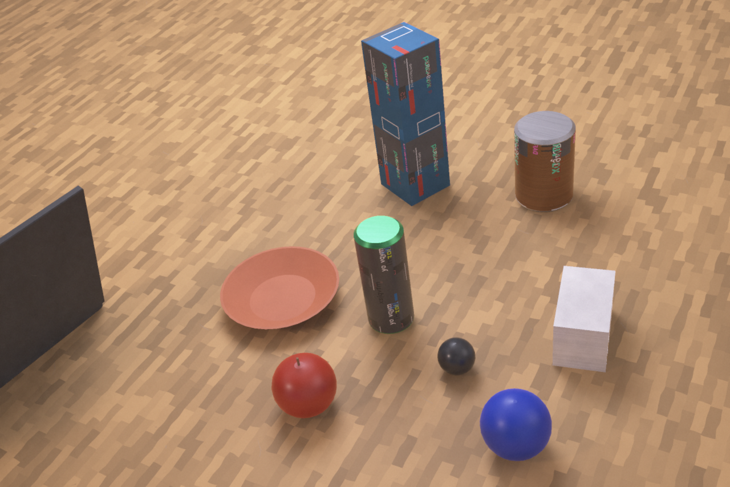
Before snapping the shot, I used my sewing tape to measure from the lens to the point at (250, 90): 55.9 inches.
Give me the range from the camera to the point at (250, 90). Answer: 55.9 inches
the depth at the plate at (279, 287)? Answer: 40.2 inches
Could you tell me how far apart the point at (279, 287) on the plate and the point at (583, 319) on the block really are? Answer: 14.6 inches
